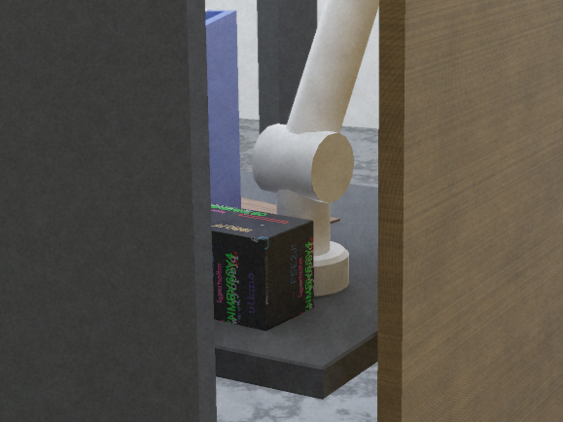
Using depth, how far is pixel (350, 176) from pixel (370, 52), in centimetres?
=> 395.6
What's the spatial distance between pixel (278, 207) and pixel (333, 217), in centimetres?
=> 25.6
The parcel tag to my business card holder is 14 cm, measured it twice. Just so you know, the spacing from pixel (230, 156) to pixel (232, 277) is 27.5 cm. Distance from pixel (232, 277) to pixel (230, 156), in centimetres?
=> 27.5
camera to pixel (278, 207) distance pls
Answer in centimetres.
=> 113
